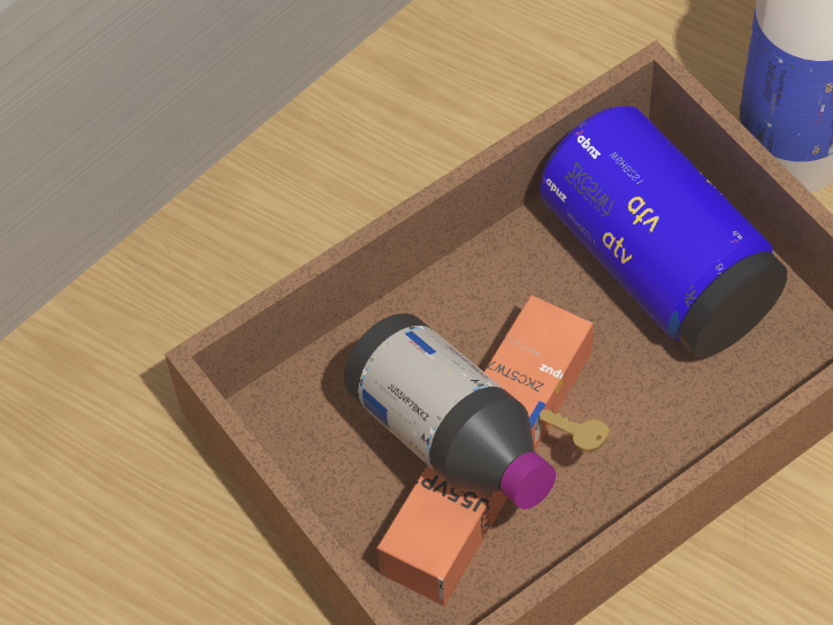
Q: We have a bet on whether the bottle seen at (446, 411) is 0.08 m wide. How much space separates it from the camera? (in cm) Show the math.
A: True size ~ 6.2 cm
Edges: (418, 456), (489, 376)
Size in the image = sqrt((489 - 418)**2 + (456 - 376)**2) = 107 px
Focal length ~ 2110 px
Depth = focal length * true size / size in the image = 2110 * 6.2 / 107 = 122.3 cm
